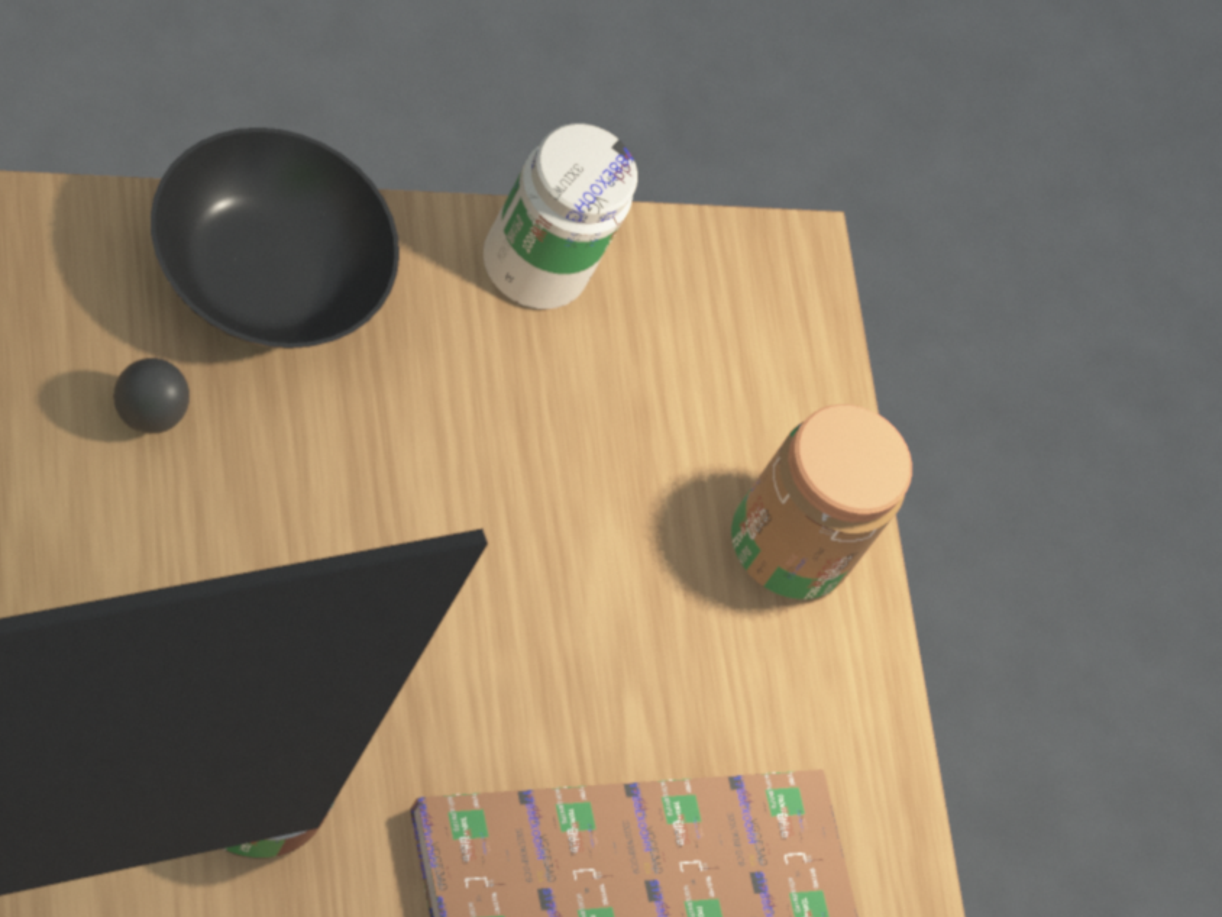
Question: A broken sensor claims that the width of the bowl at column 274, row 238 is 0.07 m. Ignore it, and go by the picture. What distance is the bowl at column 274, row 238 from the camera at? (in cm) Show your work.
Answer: Physical size ≈ 14.2 cm
Edge pixels: (152, 238), (397, 238)
Size in pixels = 397 − 152 = 245 px
Focal length ≈ 4080 px
Depth = focal length × physical size / size in pixels = 4080 × 14.2 / 245 = 236.5 cm
